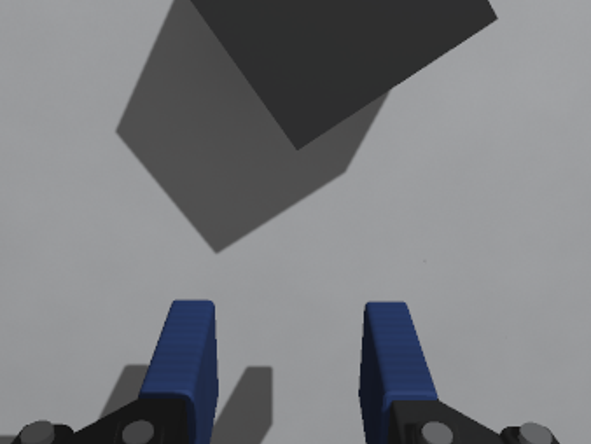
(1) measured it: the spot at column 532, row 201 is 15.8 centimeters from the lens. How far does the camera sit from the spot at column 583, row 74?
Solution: 14.3 centimeters
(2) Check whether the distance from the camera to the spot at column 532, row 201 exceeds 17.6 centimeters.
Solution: no
